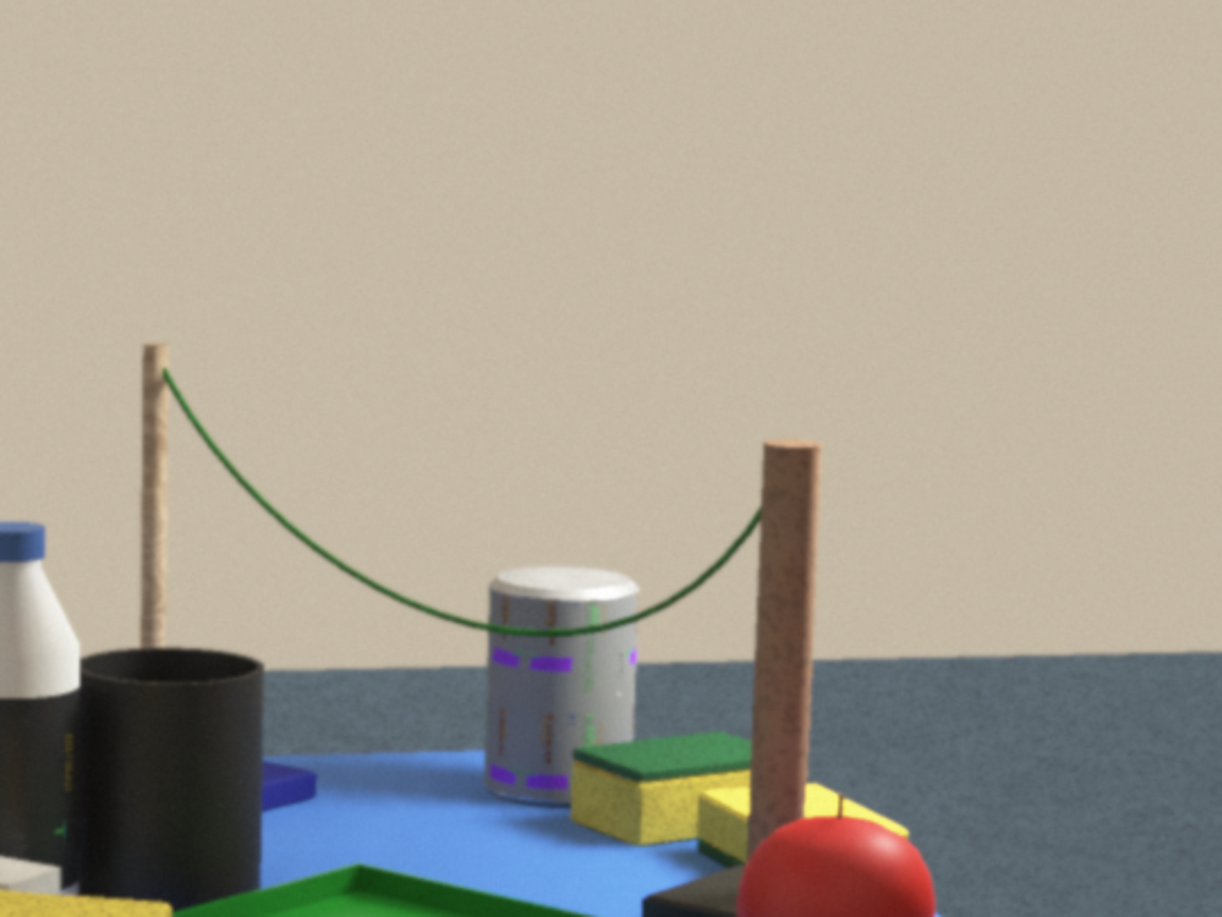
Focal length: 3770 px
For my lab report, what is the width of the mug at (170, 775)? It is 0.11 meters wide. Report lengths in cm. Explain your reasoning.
Real span = 11.0 cm, as given
No estimate is needed, so the answer is 11.0 cm.
